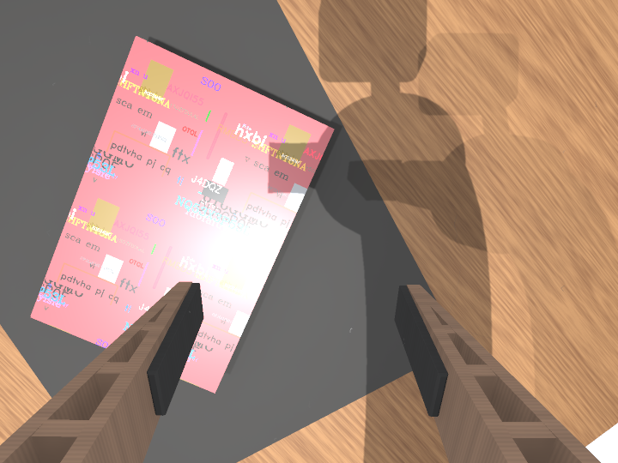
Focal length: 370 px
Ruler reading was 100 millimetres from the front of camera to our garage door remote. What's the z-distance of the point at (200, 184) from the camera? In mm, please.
258
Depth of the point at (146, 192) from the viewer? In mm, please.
258
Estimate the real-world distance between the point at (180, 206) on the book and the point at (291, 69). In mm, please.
128
